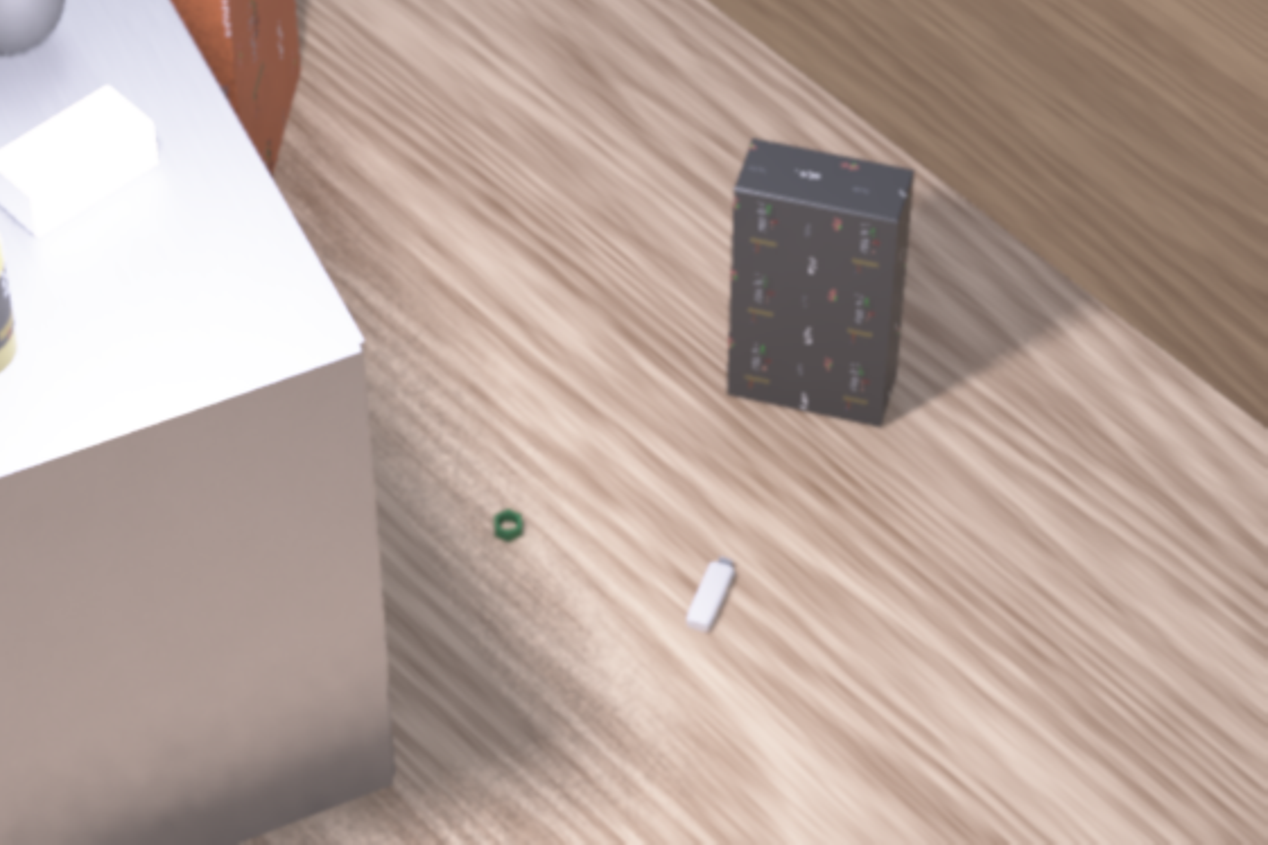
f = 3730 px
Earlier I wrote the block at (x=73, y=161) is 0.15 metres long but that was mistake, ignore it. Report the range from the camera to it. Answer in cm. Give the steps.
Actual size ≈ 7.8 cm
Edge pixels: (2, 204), (144, 116)
Apparent size = √((144 - 2)² + (204 - 116)²) = 167 px
Depth = focal length · actual size / apparent size = 3730 · 7.8 / 167 = 174.2 cm
